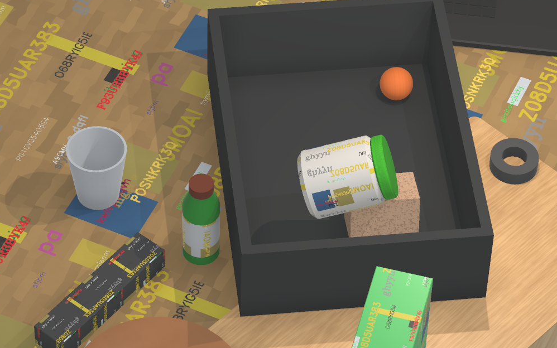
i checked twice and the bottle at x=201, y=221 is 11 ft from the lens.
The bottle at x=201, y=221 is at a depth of 11 ft.
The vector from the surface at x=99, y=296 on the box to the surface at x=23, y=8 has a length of 2 ft.
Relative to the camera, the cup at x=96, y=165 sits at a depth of 11 ft.
